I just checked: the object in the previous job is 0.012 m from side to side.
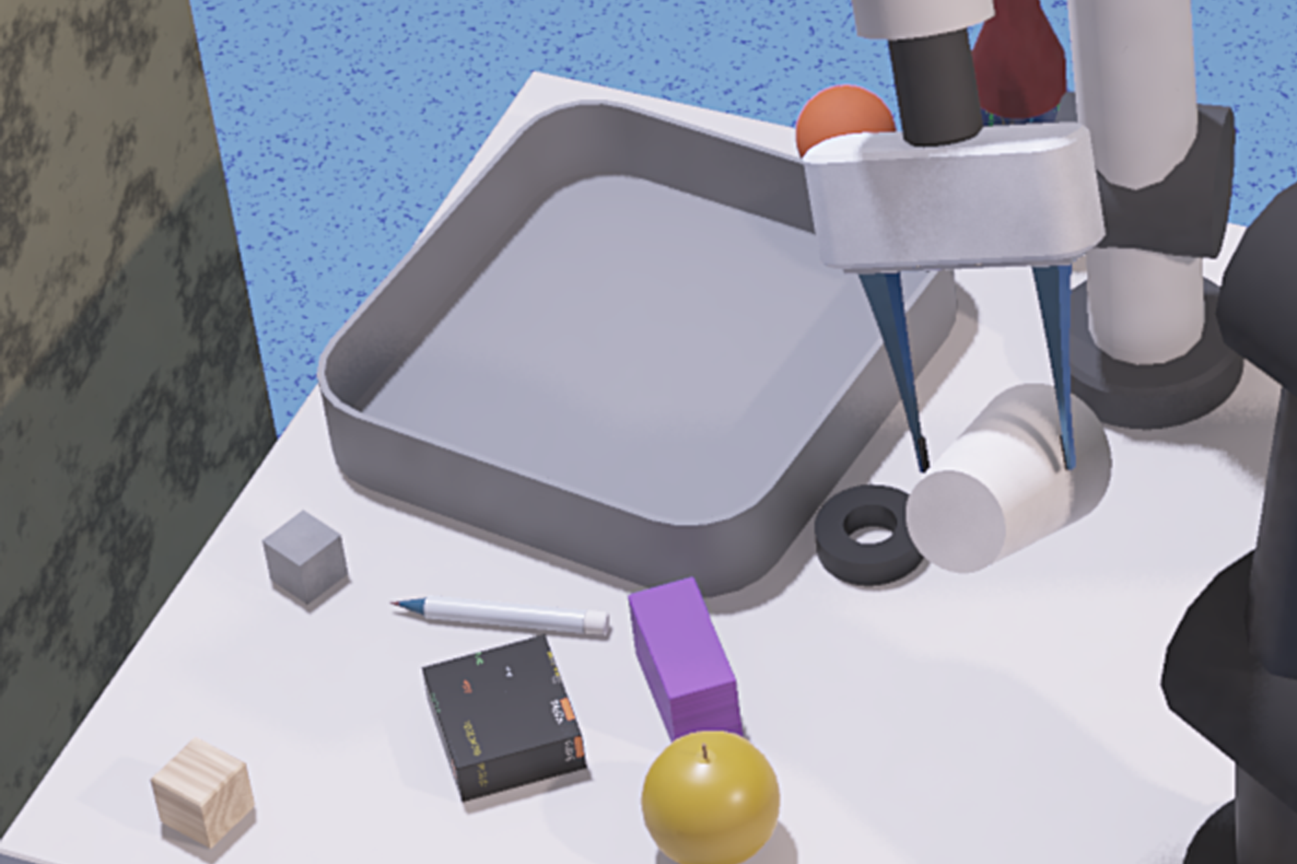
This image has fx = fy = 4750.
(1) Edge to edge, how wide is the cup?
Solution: Roughly 0.07 m
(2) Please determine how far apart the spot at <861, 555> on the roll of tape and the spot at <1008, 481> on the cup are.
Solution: Roughly 0.43 m
